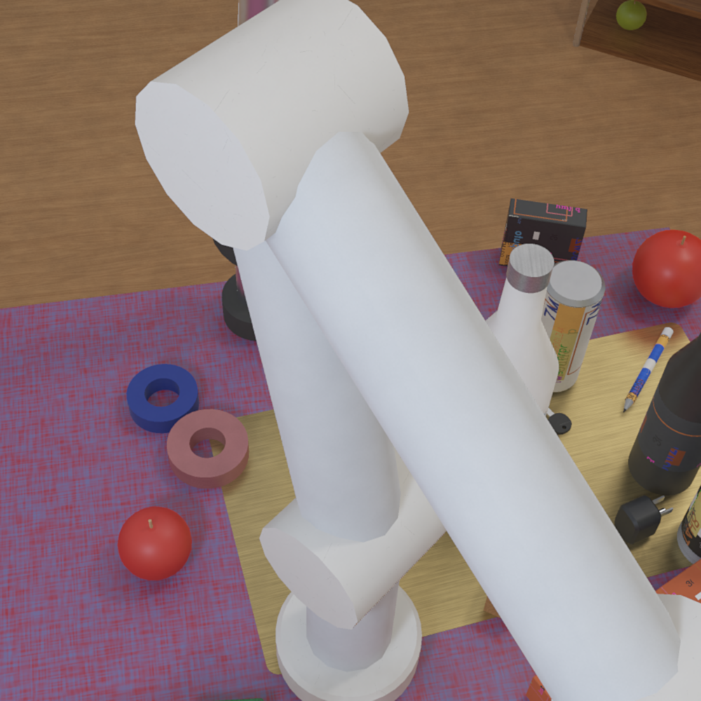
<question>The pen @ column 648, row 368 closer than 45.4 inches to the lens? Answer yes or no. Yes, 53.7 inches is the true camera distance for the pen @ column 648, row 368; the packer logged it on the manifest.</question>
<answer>no</answer>
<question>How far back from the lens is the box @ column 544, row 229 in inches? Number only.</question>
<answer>55.4</answer>
